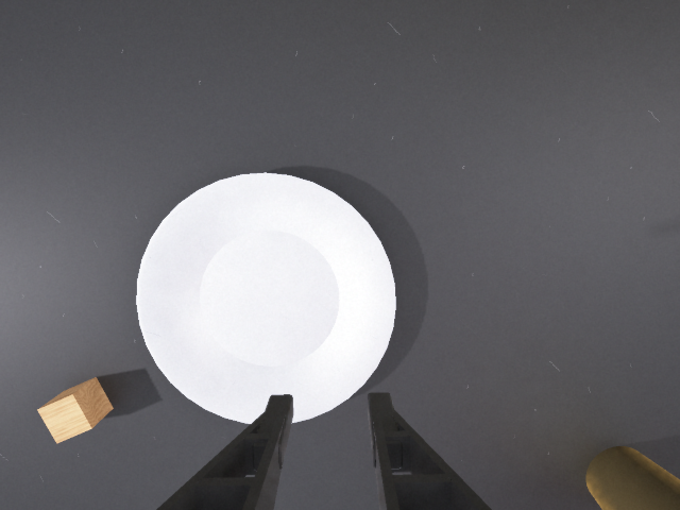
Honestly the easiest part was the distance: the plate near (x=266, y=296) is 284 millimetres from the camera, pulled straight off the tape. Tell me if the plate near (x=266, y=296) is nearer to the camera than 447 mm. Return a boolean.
true

